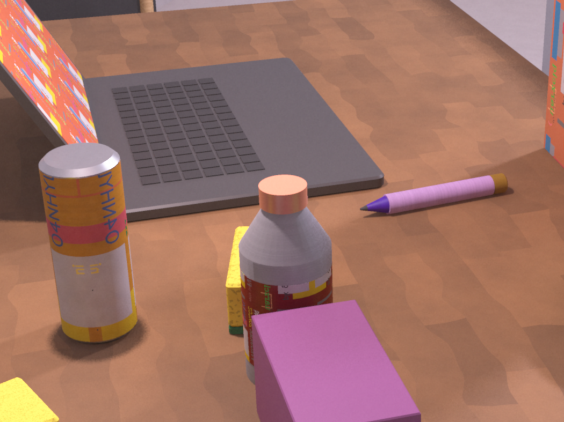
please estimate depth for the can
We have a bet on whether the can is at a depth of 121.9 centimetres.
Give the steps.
Actual size ~ 5.2 cm
Endpoints: (50, 249), (128, 237)
Size in pixels = sqrt((128 - 50)**2 + (249 - 237)**2) = 79 px
Focal length ~ 1110 px
Depth = focal length * actual size / size in pixels = 1110 * 5.2 / 79 = 73.1 cm
